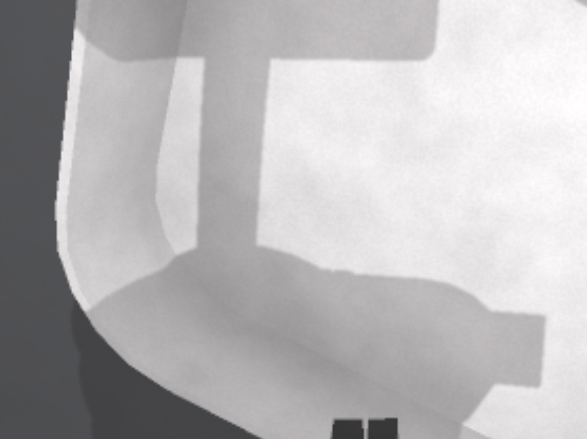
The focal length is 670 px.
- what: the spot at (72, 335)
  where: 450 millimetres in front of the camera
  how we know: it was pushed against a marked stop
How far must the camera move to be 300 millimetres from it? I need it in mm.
150 millimetres
